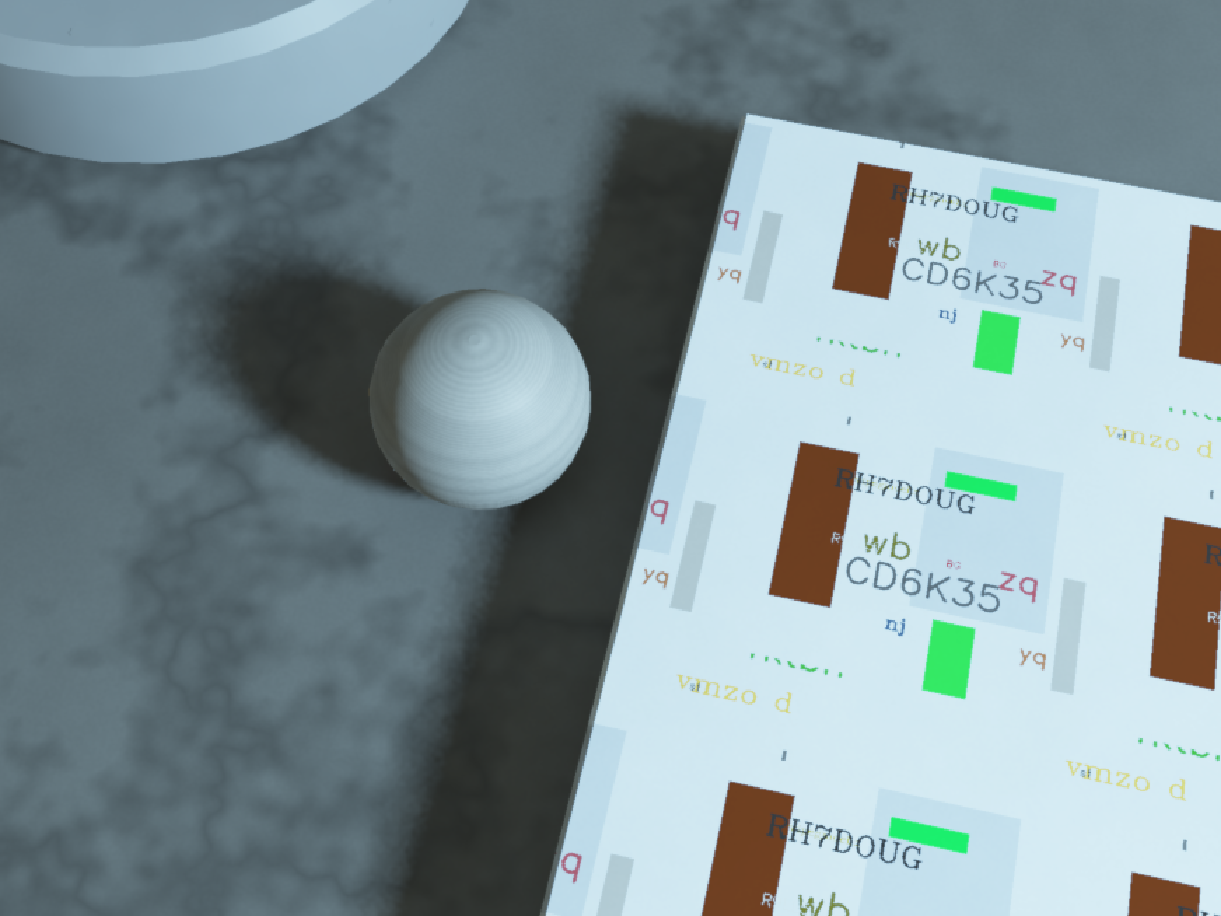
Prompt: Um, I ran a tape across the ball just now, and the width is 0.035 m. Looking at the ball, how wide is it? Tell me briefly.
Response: The ball measures 0.035 m across.

